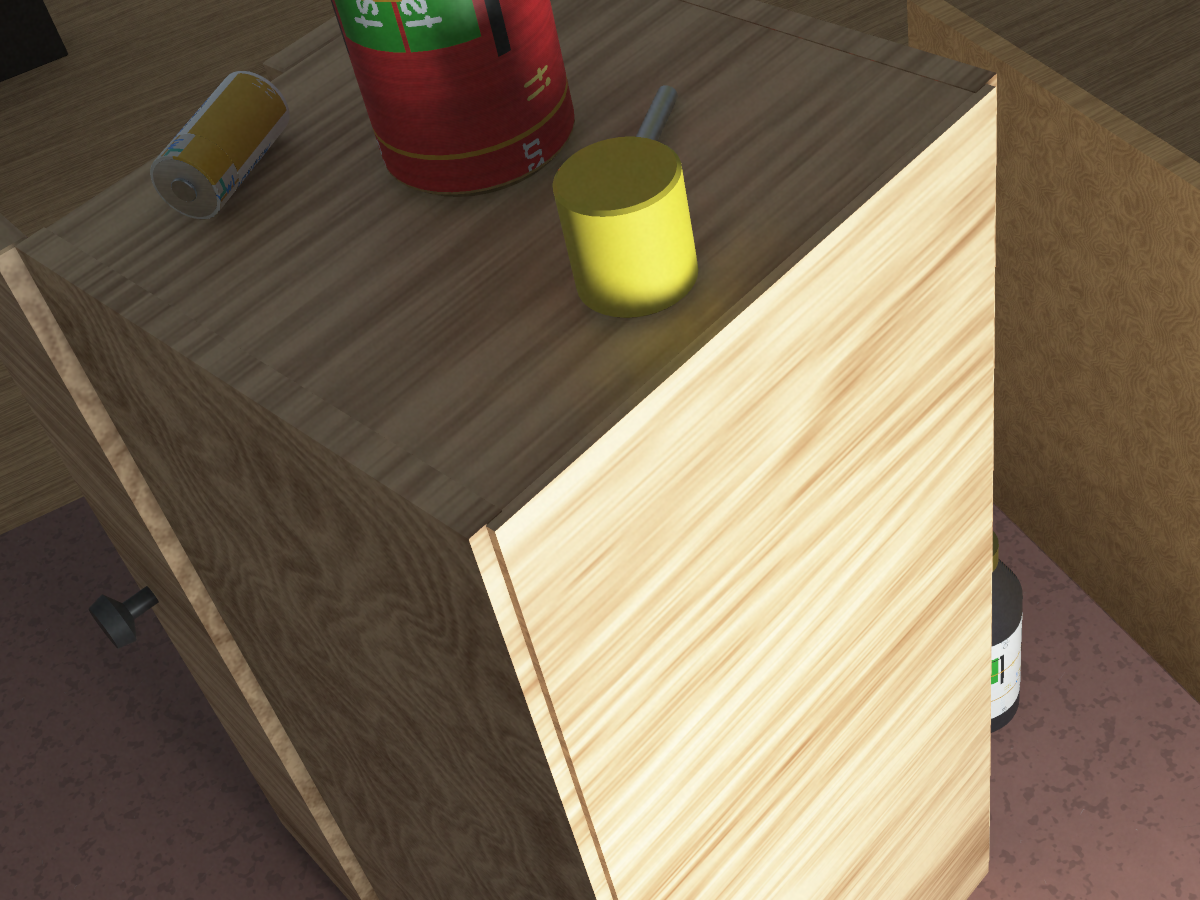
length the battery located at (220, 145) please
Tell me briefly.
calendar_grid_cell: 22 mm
That's around 55 mm.
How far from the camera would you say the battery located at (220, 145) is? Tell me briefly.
I'd say 510 mm.
